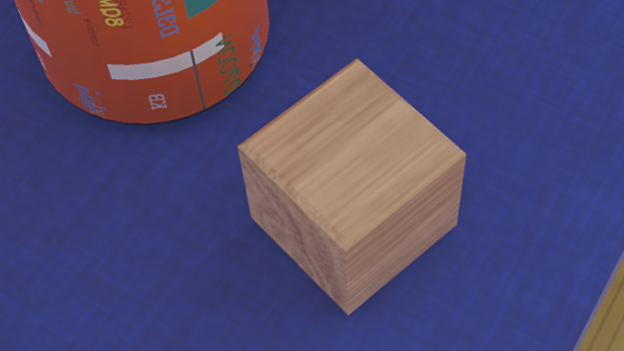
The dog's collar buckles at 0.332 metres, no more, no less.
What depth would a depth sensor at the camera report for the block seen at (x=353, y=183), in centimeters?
About 20.7 centimetres
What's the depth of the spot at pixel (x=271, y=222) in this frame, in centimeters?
About 22.8 centimetres
